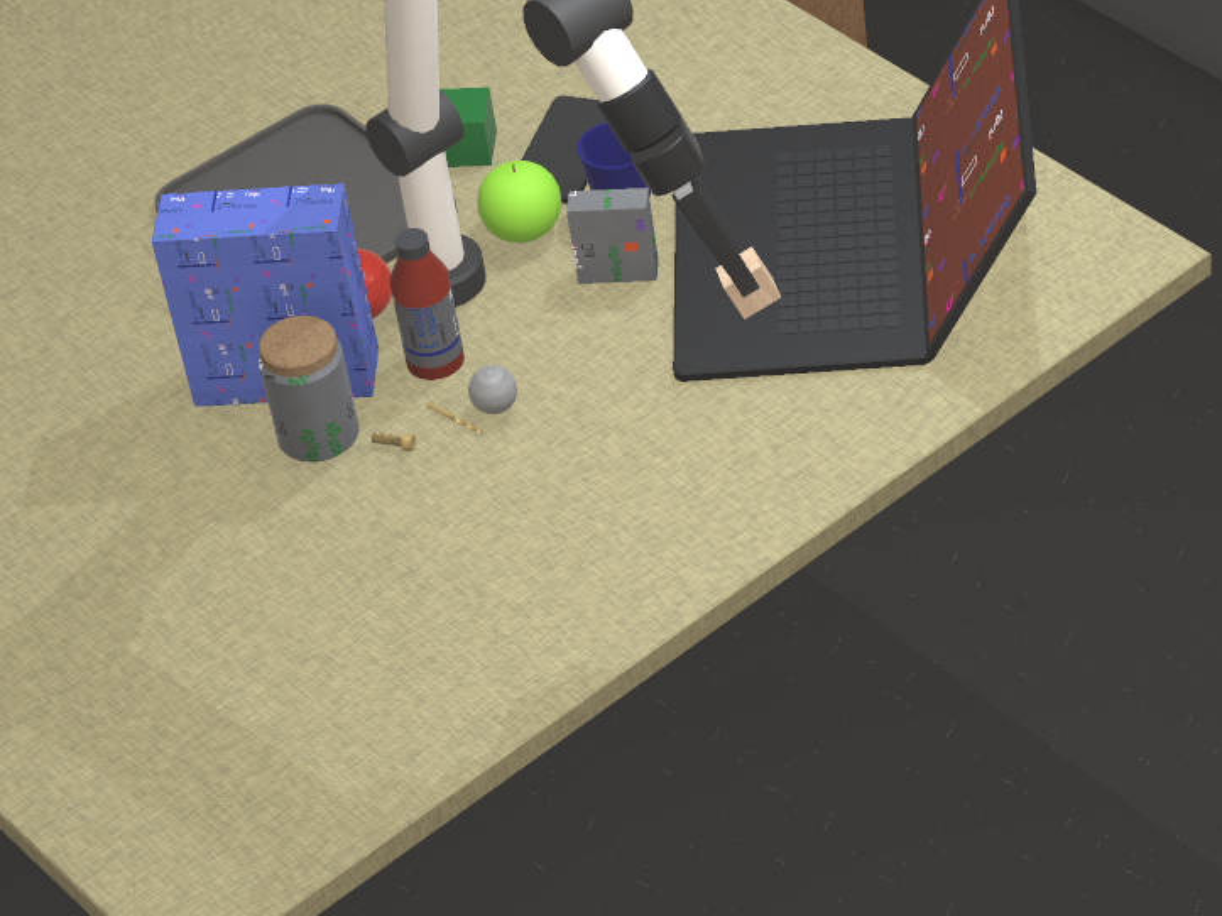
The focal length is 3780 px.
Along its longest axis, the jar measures 13 centimeters.
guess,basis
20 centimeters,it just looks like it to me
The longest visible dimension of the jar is 13 centimeters.
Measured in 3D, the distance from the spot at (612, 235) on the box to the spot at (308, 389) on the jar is 35 centimeters.
